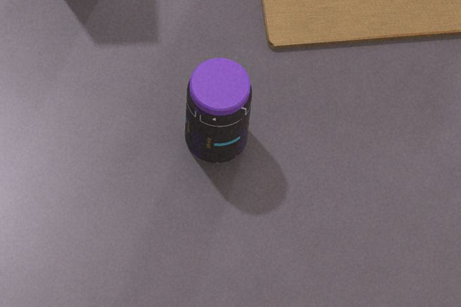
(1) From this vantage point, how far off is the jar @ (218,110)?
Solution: About 241 centimetres.
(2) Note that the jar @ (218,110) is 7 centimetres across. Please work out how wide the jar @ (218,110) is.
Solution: 7 centimetres.
